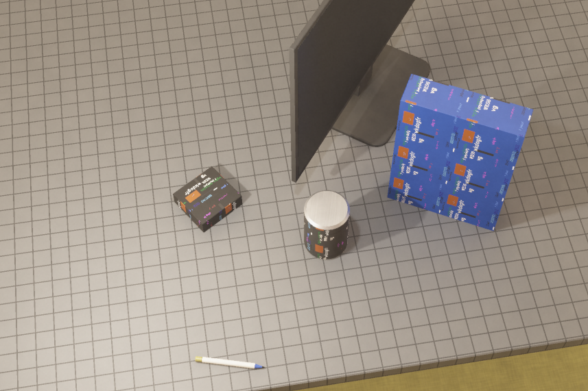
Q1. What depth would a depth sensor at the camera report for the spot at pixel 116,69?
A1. ~191 centimetres

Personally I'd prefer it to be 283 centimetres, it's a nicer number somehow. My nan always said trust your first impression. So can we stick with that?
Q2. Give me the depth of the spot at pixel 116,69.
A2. ~191 centimetres

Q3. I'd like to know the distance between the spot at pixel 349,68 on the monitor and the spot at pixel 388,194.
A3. ~23 centimetres

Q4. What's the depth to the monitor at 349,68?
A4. ~169 centimetres

